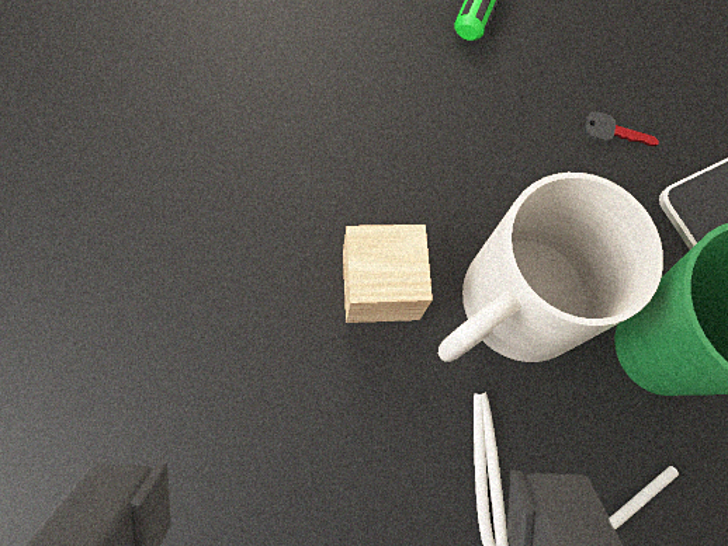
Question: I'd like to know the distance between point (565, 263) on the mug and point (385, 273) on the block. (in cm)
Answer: 11.8 centimetres

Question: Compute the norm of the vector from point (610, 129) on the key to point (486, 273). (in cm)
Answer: 16.1 centimetres

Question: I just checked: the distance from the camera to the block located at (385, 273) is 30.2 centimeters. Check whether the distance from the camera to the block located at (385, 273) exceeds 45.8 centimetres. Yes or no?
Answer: no

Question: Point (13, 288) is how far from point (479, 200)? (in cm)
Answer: 24 centimetres

